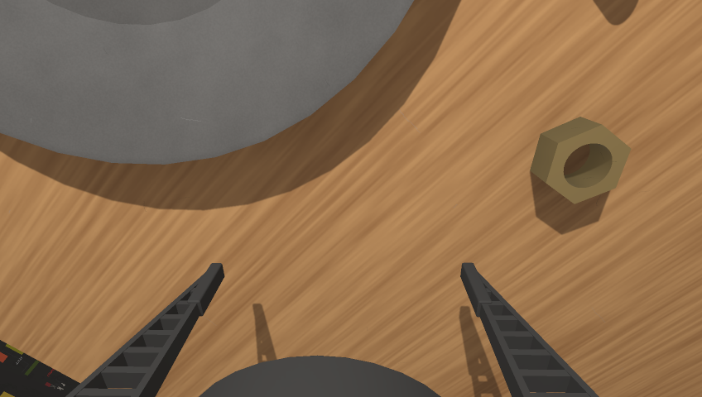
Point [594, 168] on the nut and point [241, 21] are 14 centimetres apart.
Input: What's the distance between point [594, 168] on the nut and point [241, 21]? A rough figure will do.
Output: 14 centimetres
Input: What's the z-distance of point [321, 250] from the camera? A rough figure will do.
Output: 17 centimetres
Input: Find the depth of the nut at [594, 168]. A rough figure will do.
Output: 14 centimetres
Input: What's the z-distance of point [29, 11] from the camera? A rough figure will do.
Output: 12 centimetres
